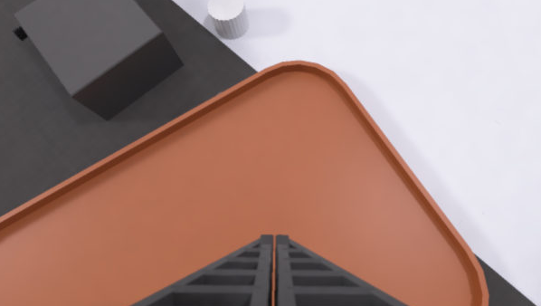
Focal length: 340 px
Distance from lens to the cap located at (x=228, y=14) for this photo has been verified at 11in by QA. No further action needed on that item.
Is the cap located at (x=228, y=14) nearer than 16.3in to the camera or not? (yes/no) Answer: yes
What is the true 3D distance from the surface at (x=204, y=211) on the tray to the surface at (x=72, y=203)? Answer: 4in
